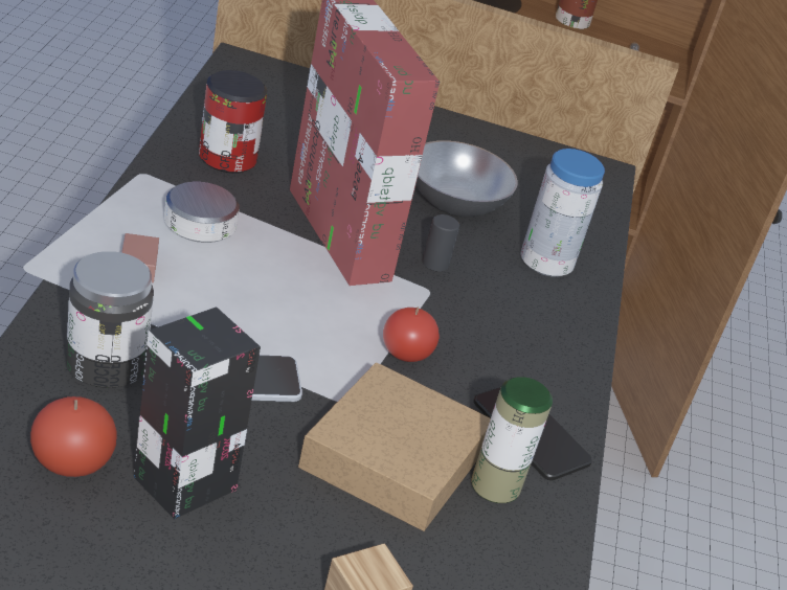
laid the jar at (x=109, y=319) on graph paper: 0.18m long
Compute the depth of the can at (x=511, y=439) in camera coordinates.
Approximately 1.7m.
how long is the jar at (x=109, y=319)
0.18m.
